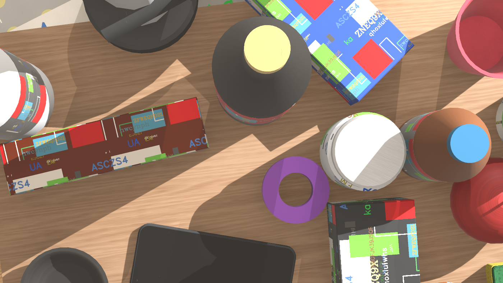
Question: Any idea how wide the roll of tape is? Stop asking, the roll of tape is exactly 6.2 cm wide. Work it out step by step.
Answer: Real size = 6.2 cm (from the question)
So the width is 6.2 cm.
